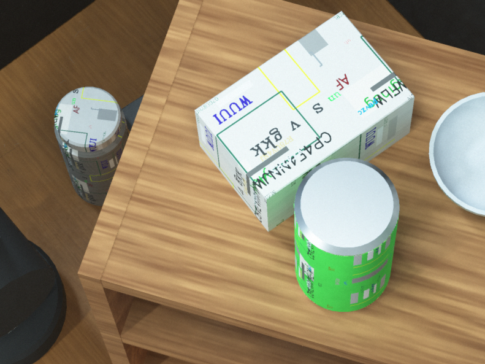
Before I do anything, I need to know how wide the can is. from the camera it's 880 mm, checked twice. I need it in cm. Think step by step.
Distance from the camera = 88.0 cm (given)
Endpoints: (294, 235), (395, 235)
Apparent size = 395 - 294 = 101 px
Focal length ≈ 1680 px
Physical size = distance from the camera × apparent size / focal length = 88.0 × 101 / 1680 = 5.3 cm
